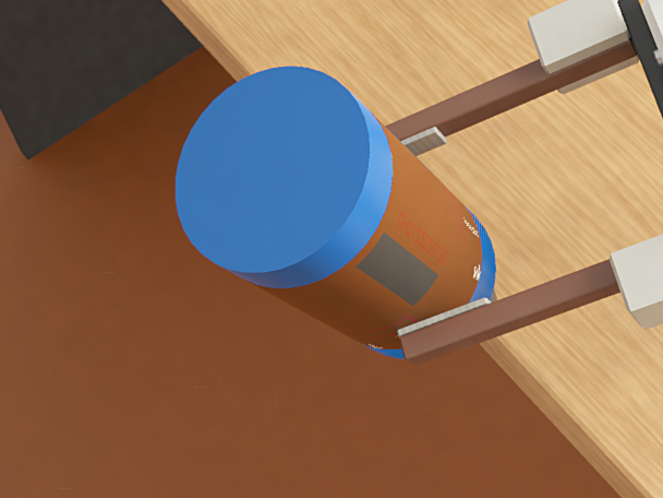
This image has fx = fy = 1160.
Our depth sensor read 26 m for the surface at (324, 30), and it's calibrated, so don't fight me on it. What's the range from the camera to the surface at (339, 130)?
Roughly 11.7 inches from the viewpoint.
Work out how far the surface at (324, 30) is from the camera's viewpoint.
It looks closer to 25.8 inches, so I'd double-check that 26 m.
